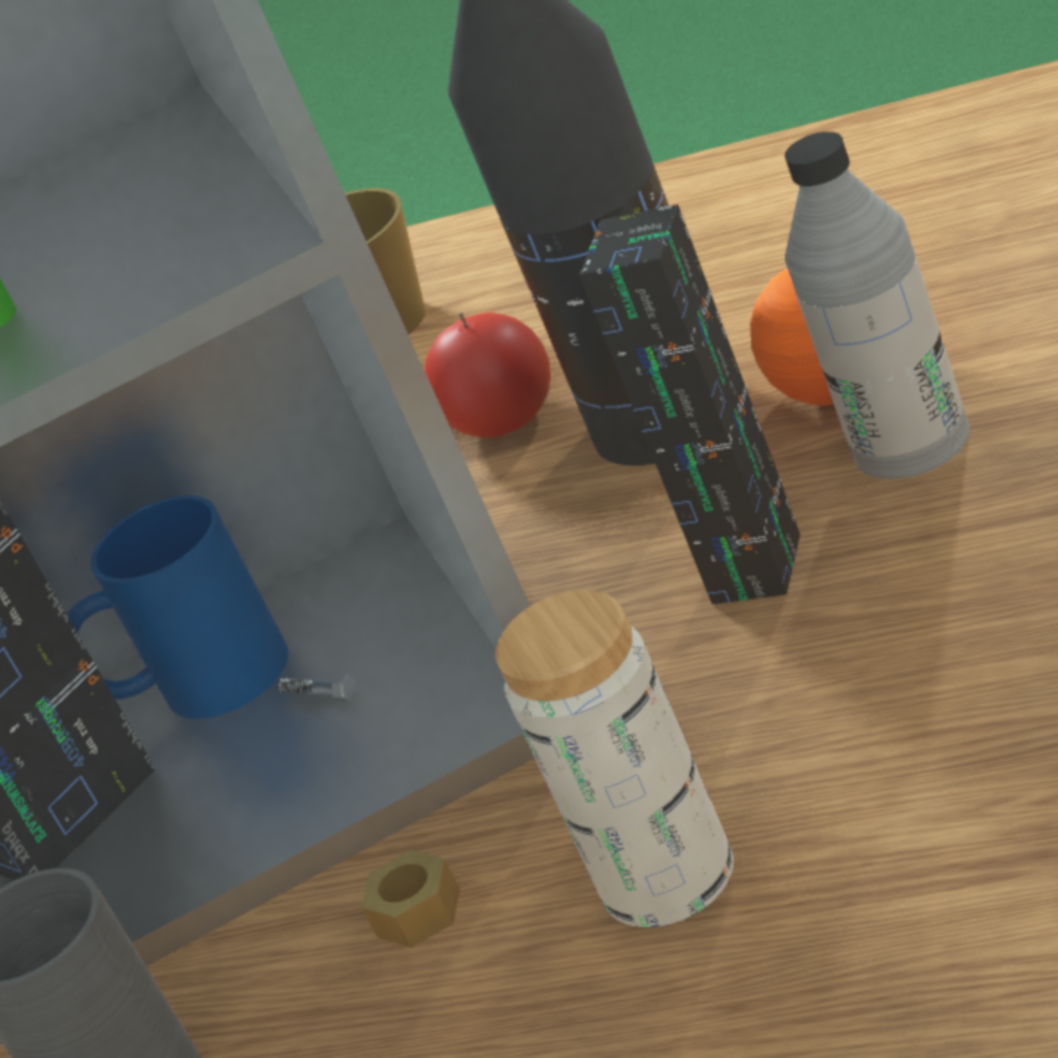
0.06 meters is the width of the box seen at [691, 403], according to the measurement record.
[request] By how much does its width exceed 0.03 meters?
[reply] 0.03 meters
